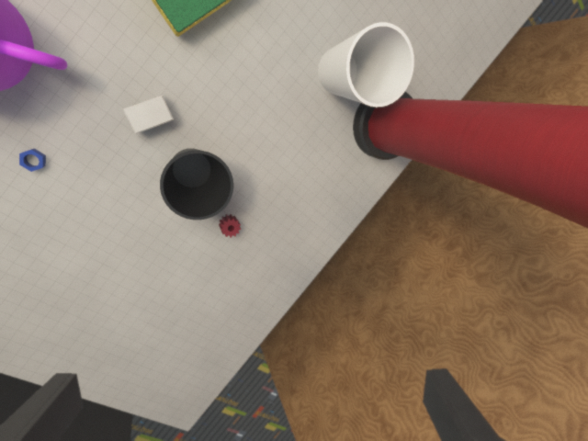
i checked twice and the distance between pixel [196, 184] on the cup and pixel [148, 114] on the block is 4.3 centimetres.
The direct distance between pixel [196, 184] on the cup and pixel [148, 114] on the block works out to 4.3 centimetres.
